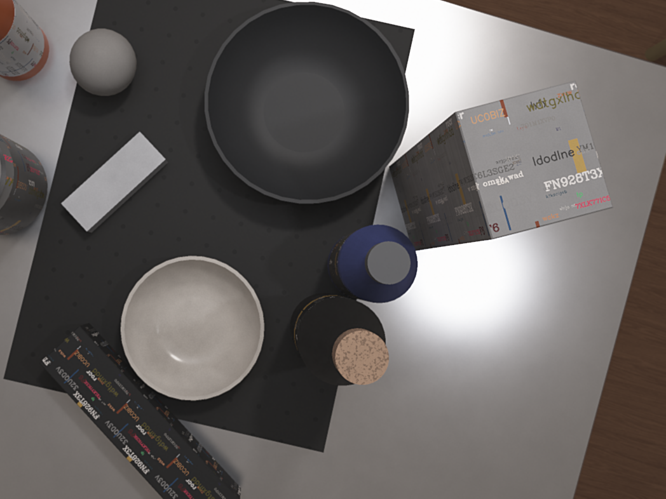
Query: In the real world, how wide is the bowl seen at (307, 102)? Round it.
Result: Looks like 17 centimeters.
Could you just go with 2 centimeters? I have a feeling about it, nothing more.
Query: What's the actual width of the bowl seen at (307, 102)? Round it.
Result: Maybe 17 centimeters.
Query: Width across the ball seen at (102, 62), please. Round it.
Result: My estimate is 6 centimeters.
